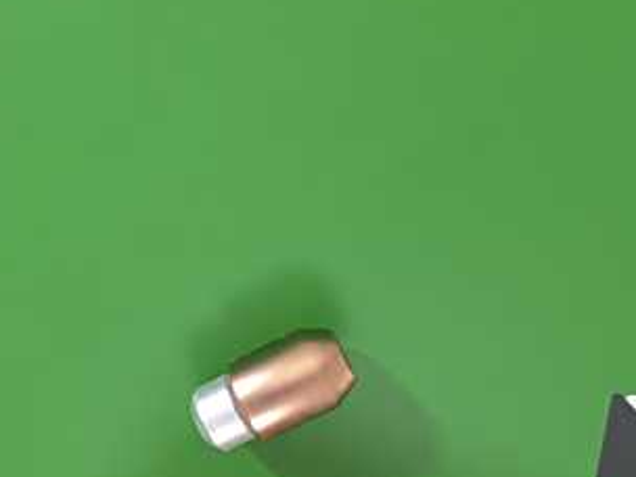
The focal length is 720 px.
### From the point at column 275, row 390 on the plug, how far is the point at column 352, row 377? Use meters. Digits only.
0.02

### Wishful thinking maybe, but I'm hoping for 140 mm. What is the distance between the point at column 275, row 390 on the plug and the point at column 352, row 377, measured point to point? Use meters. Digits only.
0.02

